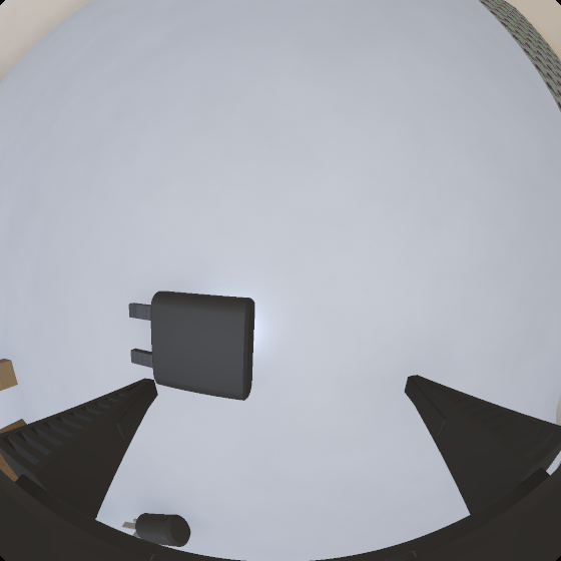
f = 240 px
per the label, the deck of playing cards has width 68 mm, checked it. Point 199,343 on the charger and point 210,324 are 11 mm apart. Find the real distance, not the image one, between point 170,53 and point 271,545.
433 mm
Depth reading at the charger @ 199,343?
106 mm
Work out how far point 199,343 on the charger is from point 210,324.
11 mm
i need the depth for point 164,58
128 mm
